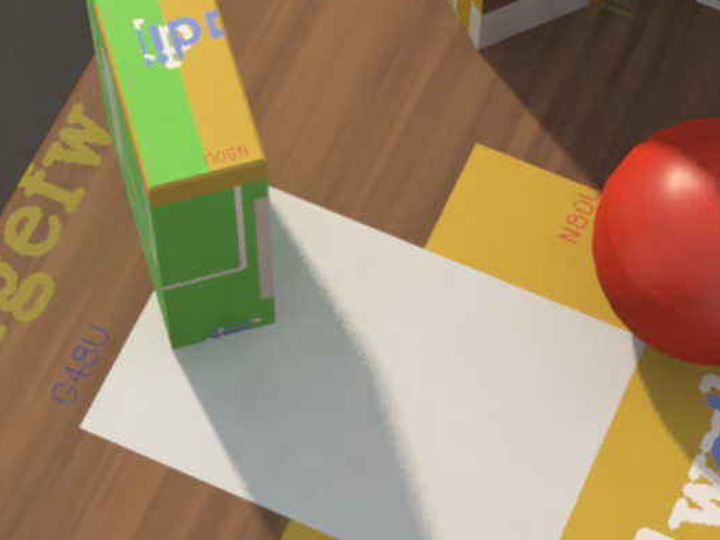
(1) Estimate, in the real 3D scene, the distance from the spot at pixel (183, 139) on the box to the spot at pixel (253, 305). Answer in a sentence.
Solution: The vector from the spot at pixel (183, 139) on the box to the spot at pixel (253, 305) has a length of 76 millimetres.
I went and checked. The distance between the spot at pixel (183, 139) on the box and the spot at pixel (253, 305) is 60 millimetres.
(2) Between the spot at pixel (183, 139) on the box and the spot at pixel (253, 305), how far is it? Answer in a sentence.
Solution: The Euclidean distance from the spot at pixel (183, 139) on the box to the spot at pixel (253, 305) measures 60 millimetres.
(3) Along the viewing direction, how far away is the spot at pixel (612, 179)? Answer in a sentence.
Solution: The distance from the camera to the spot at pixel (612, 179) is 482 millimetres.
